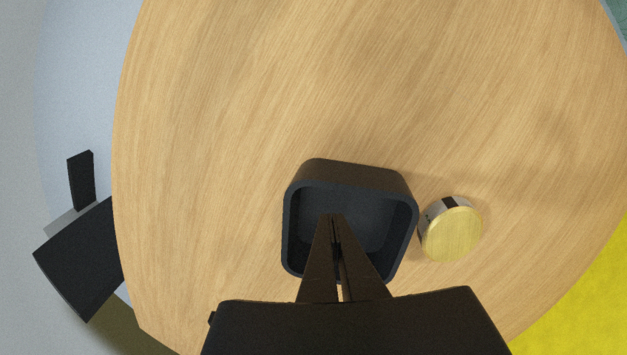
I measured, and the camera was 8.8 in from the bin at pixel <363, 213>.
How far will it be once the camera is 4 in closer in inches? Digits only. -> 4.8
